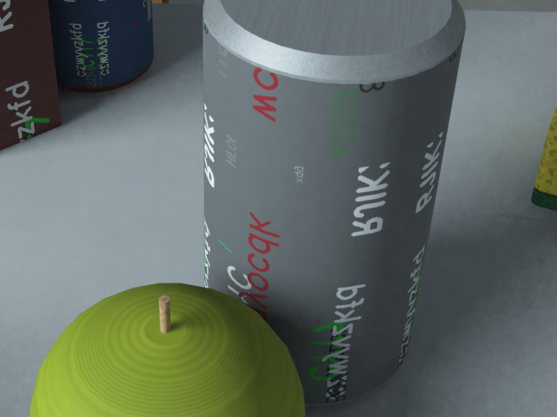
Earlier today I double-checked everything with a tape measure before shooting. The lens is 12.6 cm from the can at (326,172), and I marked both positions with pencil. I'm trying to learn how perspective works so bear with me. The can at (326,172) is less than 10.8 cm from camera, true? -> nope
